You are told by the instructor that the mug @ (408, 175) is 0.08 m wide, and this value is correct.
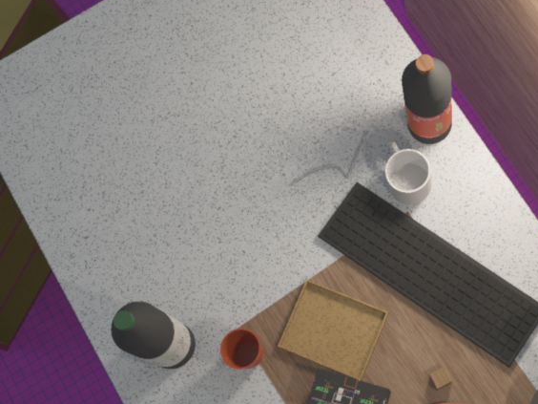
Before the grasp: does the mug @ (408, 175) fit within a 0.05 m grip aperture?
no
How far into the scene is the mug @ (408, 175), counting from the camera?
The range from the camera to the mug @ (408, 175) is 1.87 m.
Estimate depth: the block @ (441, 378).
The distance between the lens and the block @ (441, 378) is 1.74 m.
